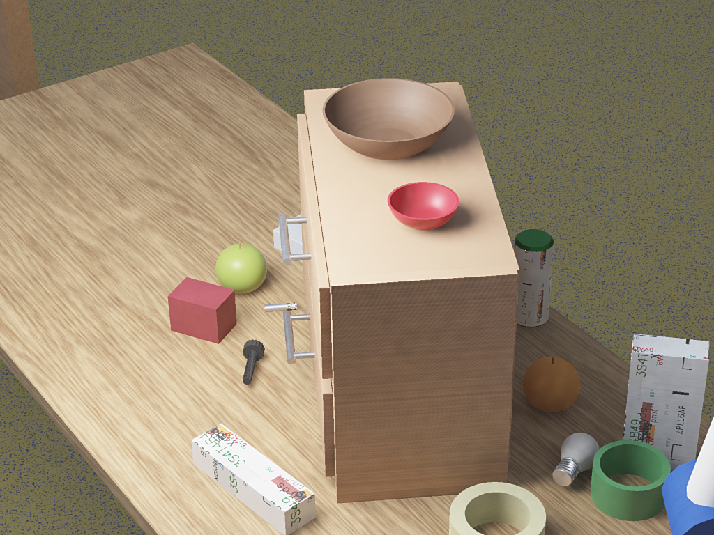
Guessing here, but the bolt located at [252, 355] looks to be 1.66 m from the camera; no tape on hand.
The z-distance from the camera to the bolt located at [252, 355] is 2.17 m.
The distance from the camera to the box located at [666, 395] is 1.93 m.
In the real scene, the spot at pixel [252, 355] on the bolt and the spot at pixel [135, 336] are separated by 0.18 m, point to point.
